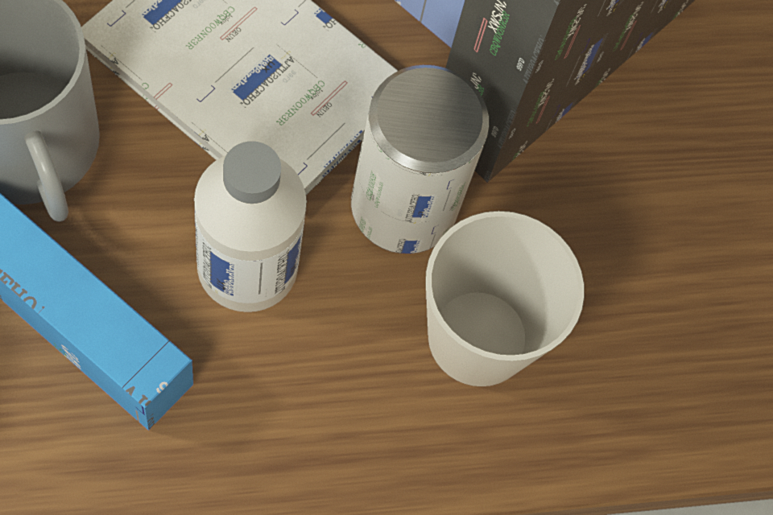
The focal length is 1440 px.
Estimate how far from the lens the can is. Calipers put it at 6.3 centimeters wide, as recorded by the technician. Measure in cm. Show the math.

Real size = 6.3 cm (from the question)
Edge pixels: (362, 148), (474, 170)
Apparent size = √((474 - 362)² + (170 - 148)²) = 114 px
Depth = focal length × real size / apparent size = 1440 × 6.3 / 114 = 79.6 cm
